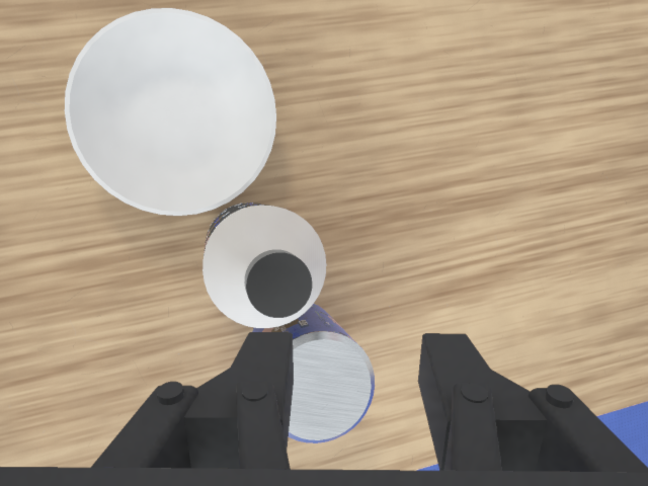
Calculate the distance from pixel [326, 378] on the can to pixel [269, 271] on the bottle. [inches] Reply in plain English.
A straight line from pixel [326, 378] on the can to pixel [269, 271] on the bottle would be 4.8 inches long.
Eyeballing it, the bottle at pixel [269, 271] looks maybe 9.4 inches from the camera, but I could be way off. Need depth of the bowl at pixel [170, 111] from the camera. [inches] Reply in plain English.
The bowl at pixel [170, 111] sits 15.1 inches from the camera.
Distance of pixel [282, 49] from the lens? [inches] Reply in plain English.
The depth of pixel [282, 49] is 15.8 inches.
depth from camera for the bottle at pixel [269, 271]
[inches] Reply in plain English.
The range from the camera to the bottle at pixel [269, 271] is 8.9 inches.
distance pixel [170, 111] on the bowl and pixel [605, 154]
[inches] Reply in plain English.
Measured in 3D, the distance from pixel [170, 111] on the bowl to pixel [605, 154] is 15.5 inches.
